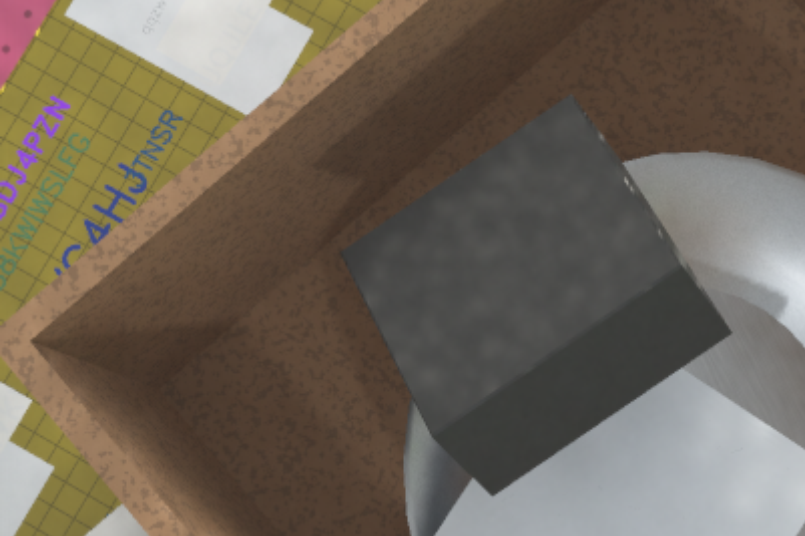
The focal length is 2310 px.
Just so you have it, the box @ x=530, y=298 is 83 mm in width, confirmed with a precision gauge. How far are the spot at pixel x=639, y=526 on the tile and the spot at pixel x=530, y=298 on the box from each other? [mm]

Approx. 91 mm.

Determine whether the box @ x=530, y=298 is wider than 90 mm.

No.

